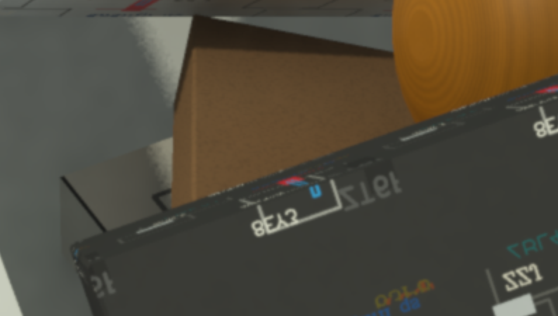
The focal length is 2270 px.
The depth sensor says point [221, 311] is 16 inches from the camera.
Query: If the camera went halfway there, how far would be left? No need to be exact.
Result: 8 inches.
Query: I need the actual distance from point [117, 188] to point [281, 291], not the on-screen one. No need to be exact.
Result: 8 inches.
